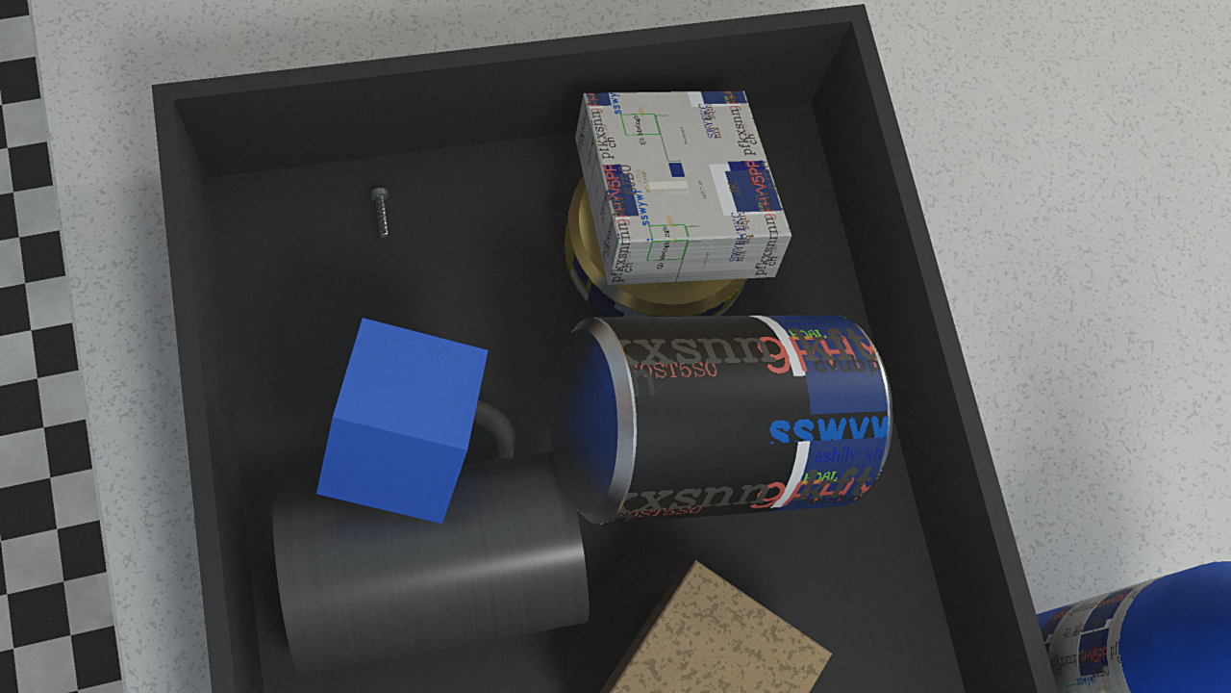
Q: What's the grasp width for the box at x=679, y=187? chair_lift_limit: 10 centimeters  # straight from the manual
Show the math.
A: Depth ≈ 54.4 cm
Endpoints: (586, 189), (773, 180)
Size in pixels = √((773 - 586)² + (189 - 180)²) = 187 px
Focal length ≈ 1330 px
True size = depth · size in pixels / focal length = 54.4 · 187 / 1330 = 7.6 cm
